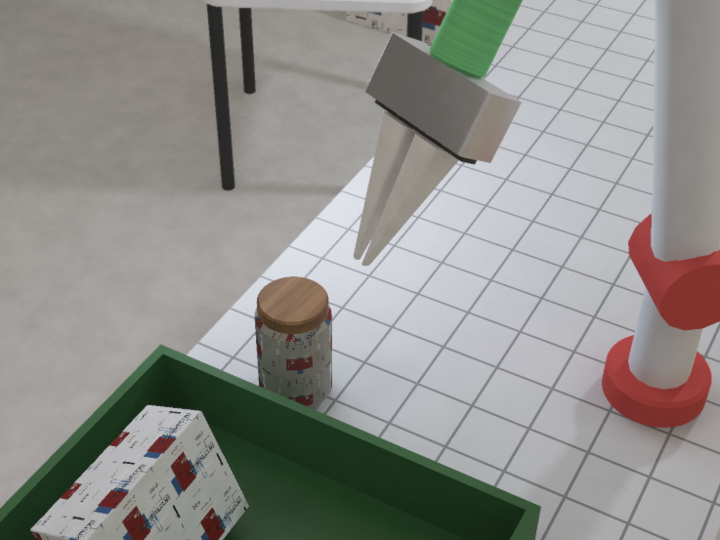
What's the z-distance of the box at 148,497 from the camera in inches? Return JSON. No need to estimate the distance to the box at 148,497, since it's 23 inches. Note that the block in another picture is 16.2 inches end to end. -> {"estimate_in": 23}
